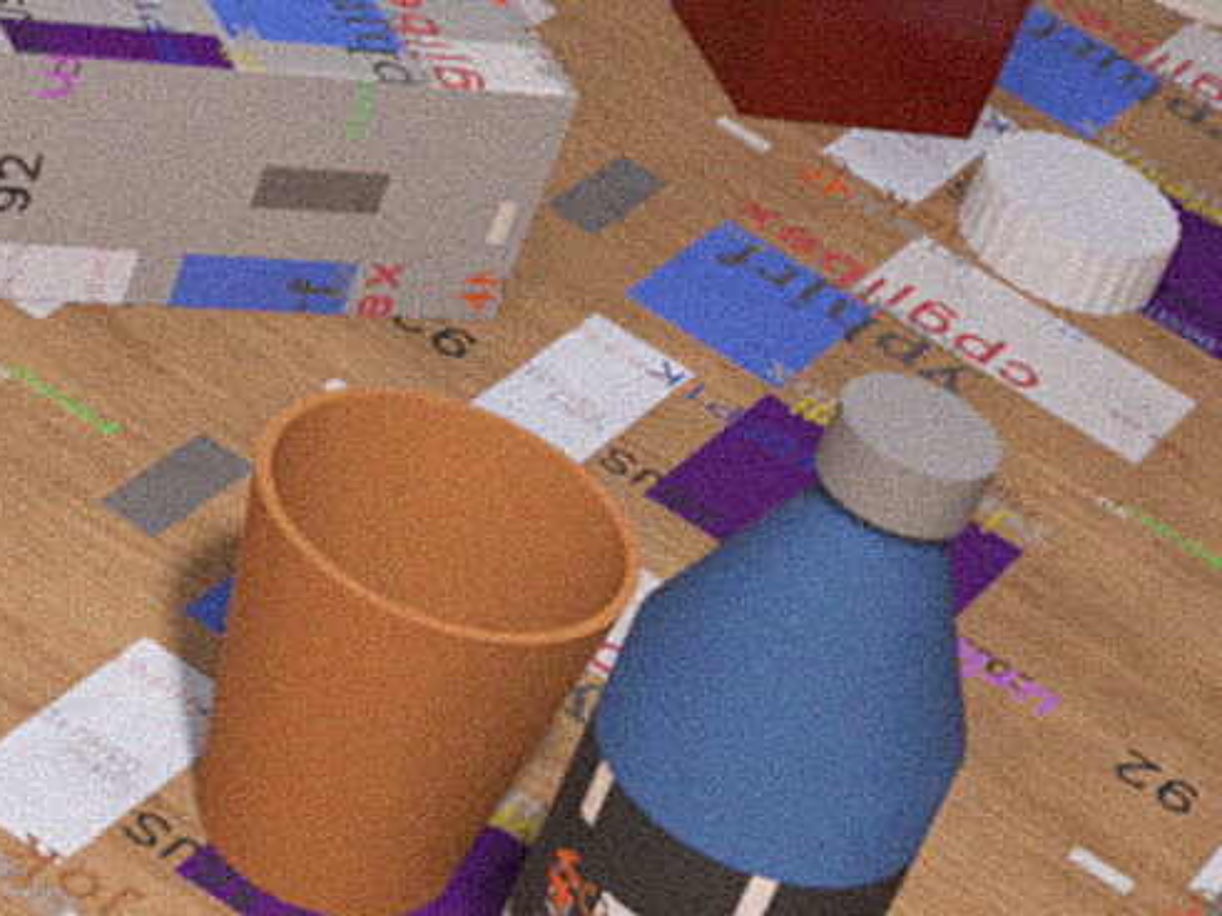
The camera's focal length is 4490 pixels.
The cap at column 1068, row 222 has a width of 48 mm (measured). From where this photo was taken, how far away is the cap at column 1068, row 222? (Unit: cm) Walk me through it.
Actual span = 4.8 cm, as given
Edge pixels: (975, 177), (1162, 270)
Span in pixels = √((1162 − 975)² + (270 − 177)²) = 209 px
Depth = focal length × actual span / span in pixels = 4490 × 4.8 / 209 = 103.1 cm
